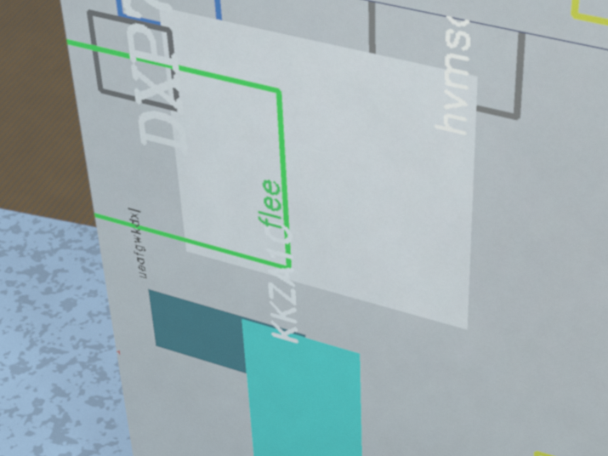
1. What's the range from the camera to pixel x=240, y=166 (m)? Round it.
0.31
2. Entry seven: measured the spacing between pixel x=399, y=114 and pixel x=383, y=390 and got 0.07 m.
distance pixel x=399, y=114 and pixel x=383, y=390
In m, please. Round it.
0.07
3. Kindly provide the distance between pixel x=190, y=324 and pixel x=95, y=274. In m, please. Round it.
0.19
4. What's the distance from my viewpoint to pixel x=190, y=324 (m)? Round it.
0.33
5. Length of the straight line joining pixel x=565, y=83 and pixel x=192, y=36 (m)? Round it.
0.07
